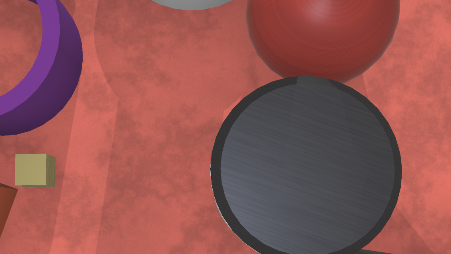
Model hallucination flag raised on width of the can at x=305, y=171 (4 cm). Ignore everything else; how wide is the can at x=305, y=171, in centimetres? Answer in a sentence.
The can at x=305, y=171 has a width of 7.3 centimeters.
